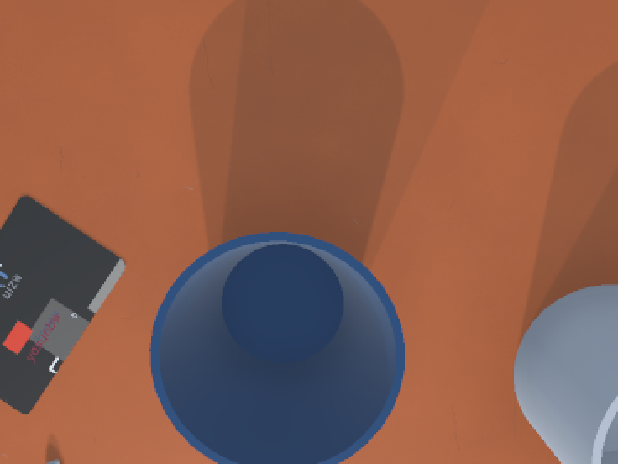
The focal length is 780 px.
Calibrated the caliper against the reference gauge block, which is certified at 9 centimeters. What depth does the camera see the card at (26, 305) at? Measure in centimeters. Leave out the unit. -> 34.1
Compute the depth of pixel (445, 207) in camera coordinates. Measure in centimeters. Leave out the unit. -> 33.9
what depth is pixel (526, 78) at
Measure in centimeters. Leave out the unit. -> 33.3
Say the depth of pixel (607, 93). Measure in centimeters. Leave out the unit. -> 33.4
